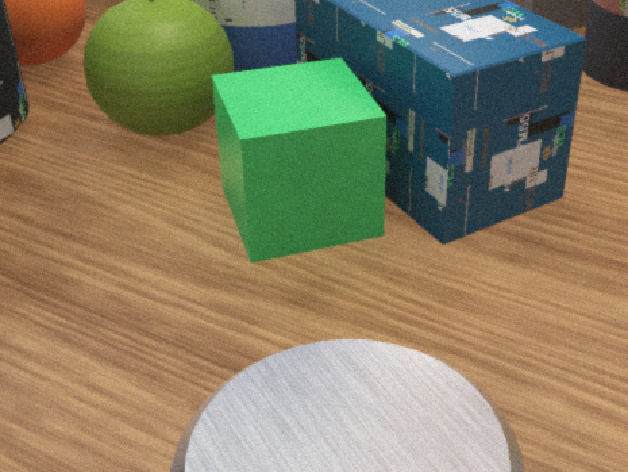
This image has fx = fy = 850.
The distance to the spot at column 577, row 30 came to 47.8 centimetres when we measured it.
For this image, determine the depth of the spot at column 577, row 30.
47.8 centimetres
